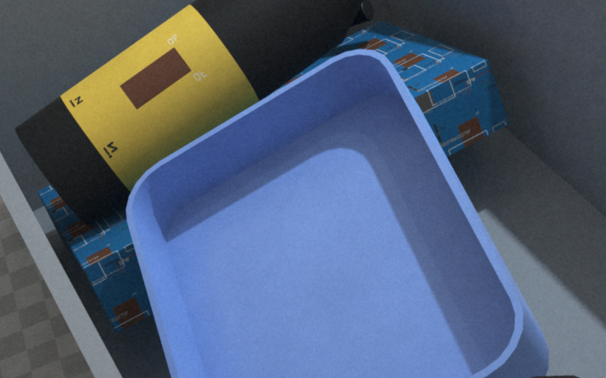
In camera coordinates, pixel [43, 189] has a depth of 102.6 cm.
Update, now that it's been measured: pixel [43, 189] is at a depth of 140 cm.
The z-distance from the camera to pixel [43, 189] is 140 cm.
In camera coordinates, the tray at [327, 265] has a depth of 107.2 cm.
